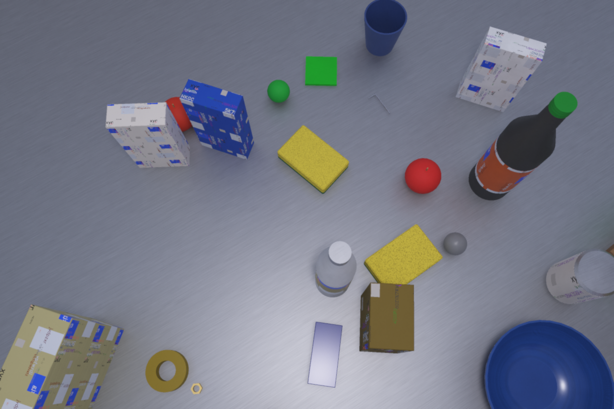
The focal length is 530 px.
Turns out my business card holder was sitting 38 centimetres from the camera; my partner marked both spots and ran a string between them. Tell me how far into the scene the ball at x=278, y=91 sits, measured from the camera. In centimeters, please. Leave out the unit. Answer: 98
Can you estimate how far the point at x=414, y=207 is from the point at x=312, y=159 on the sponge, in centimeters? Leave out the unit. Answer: 20.2
